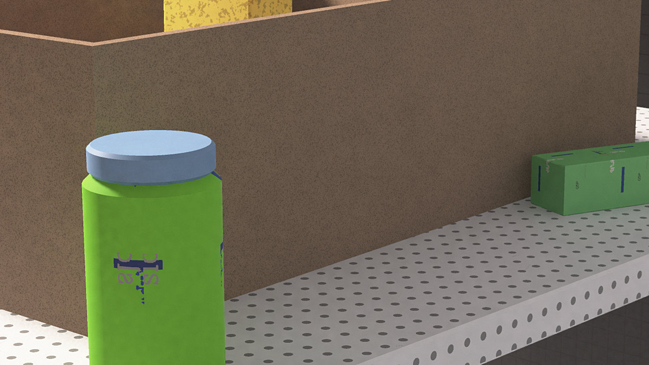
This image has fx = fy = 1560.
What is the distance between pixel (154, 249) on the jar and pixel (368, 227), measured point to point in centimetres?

32 centimetres

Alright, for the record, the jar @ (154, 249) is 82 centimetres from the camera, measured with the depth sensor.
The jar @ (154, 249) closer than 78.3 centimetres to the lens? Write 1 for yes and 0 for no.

0

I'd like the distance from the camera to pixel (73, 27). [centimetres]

144.7 centimetres

